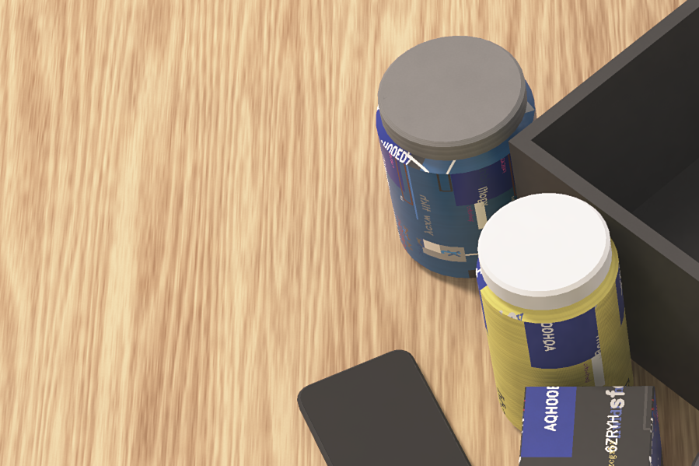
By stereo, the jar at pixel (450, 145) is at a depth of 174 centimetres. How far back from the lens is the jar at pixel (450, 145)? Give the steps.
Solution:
Depth ≈ 174.0 cm (from the question)
No estimate is needed, so the answer is 174.0 cm.
